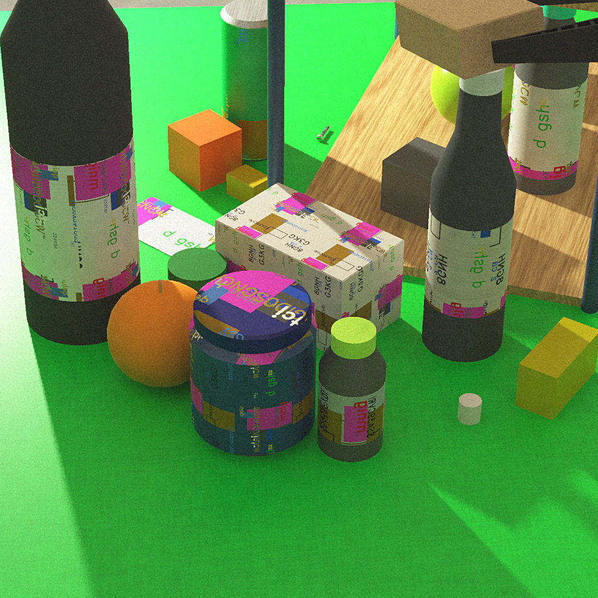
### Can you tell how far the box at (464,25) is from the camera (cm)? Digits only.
94.3

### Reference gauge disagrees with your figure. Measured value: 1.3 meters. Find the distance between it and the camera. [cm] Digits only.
130

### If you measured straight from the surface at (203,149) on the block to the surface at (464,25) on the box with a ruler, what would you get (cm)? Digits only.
78.6

